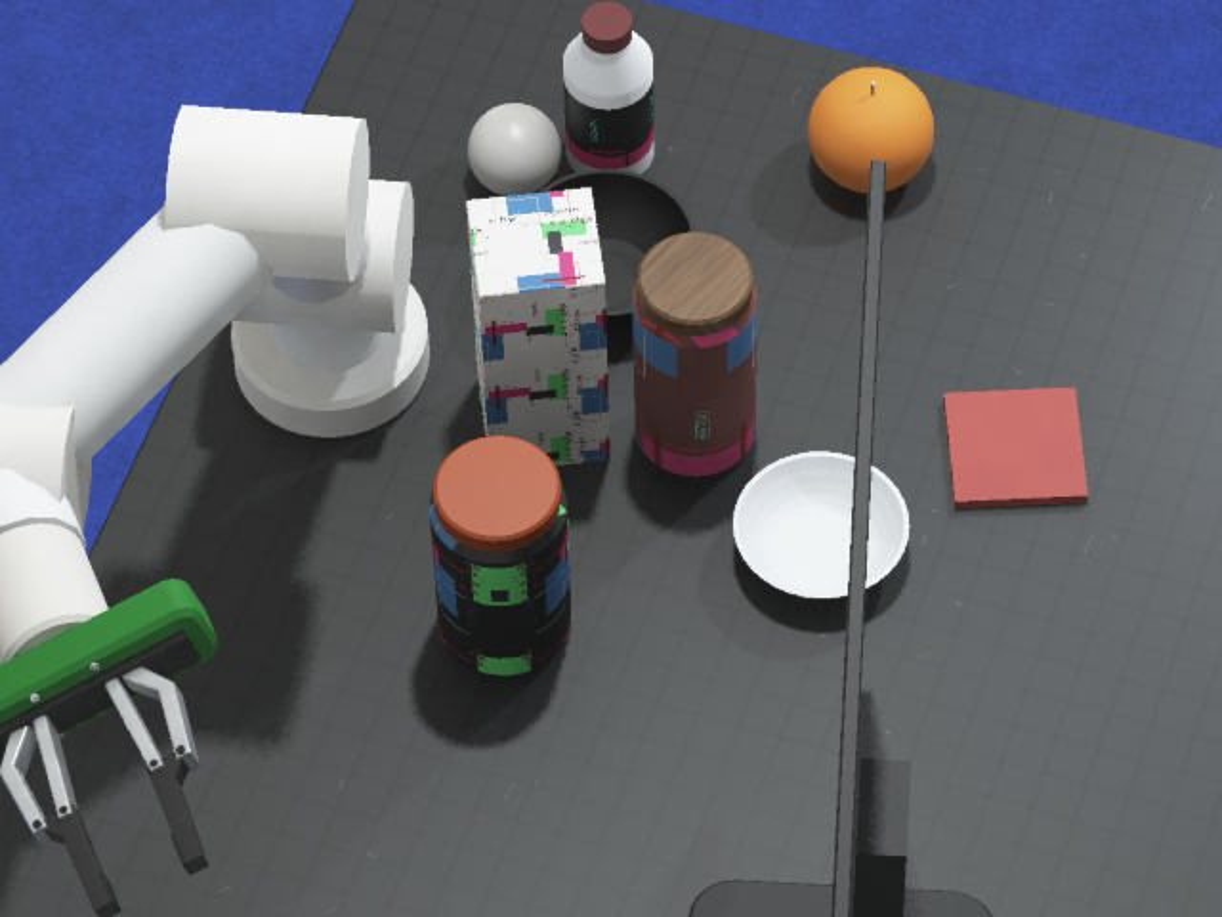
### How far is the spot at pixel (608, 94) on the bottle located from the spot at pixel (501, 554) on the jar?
0.36 m

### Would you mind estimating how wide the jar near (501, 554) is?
0.07 m

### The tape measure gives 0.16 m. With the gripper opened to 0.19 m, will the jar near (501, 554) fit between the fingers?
yes

